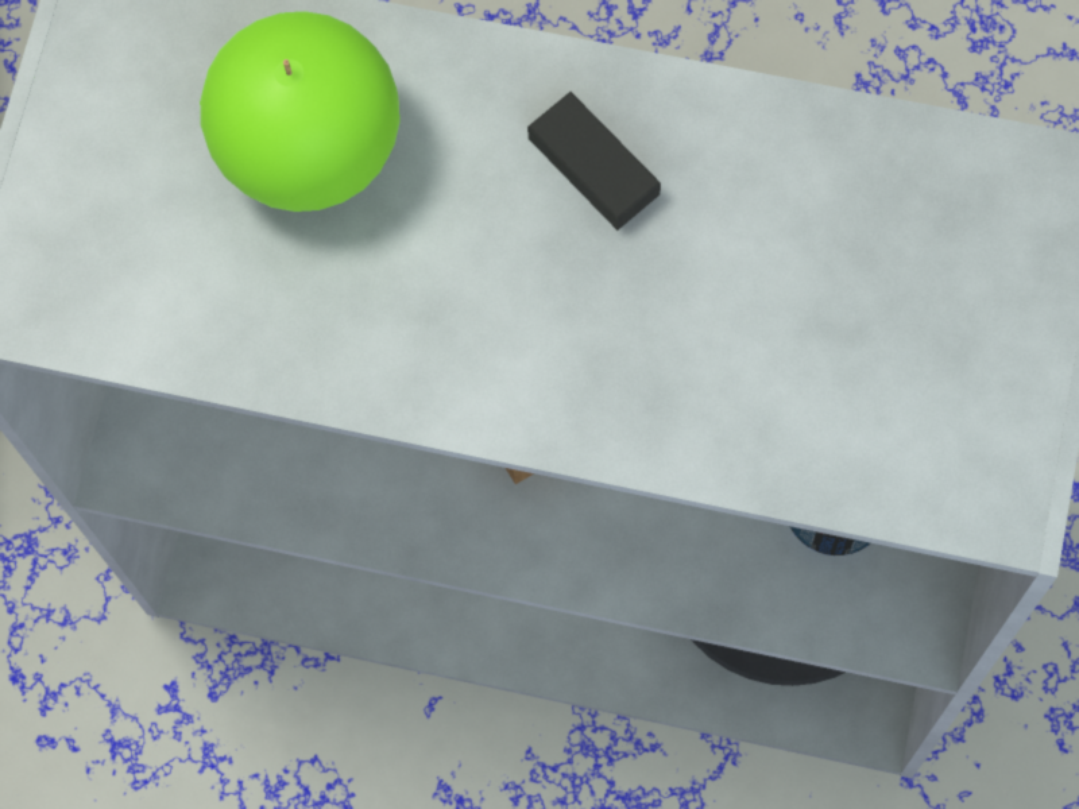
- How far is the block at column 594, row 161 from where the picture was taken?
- About 107.9 centimetres.
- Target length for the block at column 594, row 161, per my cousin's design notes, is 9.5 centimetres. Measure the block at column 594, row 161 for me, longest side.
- About 6 centimetres.
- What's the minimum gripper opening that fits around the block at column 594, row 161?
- About 2.8 centimetres.
